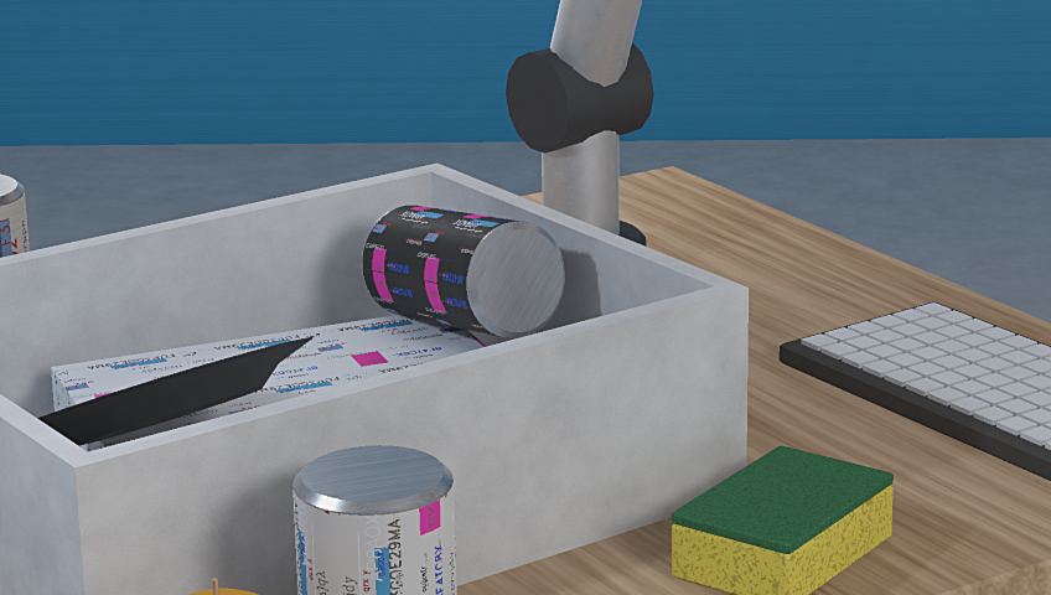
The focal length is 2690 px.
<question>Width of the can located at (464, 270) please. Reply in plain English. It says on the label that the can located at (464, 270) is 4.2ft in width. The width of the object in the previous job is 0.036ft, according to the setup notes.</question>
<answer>I think there's been a mix-up: it looks like 0.2ft, not 4.2ft.</answer>
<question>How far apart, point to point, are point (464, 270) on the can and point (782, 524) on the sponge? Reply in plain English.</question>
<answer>About 0.8ft.</answer>
